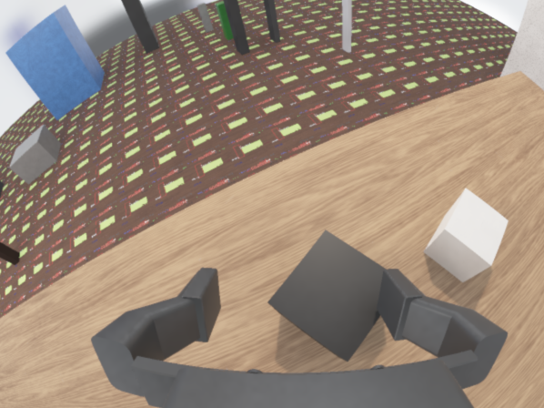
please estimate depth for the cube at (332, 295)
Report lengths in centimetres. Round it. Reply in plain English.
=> The distance from the camera to the cube at (332, 295) is 15 cm.
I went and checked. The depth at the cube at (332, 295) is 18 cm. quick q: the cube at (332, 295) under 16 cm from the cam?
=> no
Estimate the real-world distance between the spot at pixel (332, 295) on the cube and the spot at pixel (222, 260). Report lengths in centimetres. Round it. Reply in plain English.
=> Going straight from the spot at pixel (332, 295) on the cube to the spot at pixel (222, 260) covers 15 cm.
